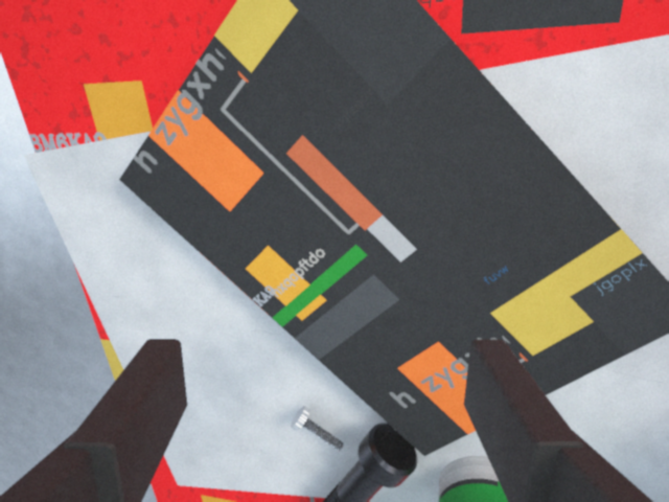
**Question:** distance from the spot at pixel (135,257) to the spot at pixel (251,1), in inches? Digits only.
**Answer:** 6

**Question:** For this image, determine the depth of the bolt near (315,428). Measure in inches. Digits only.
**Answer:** 10.4

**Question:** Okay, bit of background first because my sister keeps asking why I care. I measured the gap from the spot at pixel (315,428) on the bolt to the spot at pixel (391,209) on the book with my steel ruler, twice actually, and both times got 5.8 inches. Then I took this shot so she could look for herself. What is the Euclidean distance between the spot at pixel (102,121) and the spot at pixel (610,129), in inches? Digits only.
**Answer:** 8.8

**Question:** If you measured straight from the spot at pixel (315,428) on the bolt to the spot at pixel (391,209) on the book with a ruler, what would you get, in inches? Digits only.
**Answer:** 5.8

